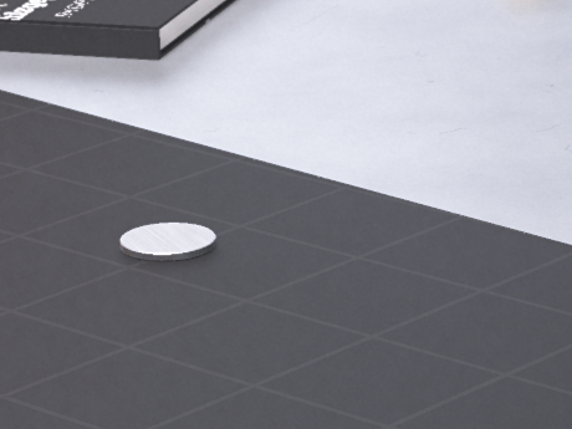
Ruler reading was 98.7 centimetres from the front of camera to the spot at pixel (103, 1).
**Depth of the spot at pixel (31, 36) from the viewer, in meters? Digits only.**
0.971

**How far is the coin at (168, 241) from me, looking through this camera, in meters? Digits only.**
0.806

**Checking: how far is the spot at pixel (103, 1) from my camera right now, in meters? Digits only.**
0.987

